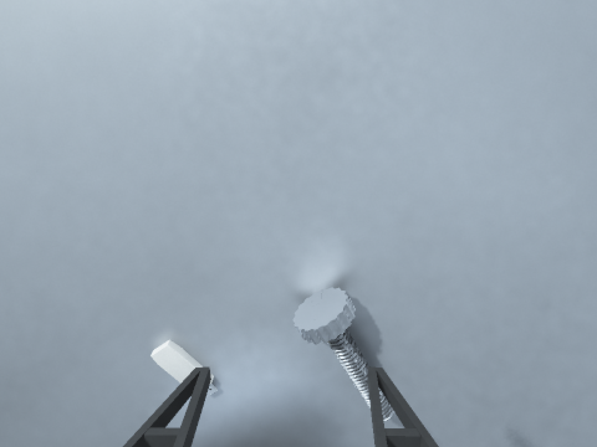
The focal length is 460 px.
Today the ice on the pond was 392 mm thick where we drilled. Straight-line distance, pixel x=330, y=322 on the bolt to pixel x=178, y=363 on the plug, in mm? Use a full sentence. Pixel x=330, y=322 on the bolt and pixel x=178, y=363 on the plug are 94 mm apart.
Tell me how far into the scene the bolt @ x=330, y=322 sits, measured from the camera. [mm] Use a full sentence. The distance from the camera to the bolt @ x=330, y=322 is 203 mm.
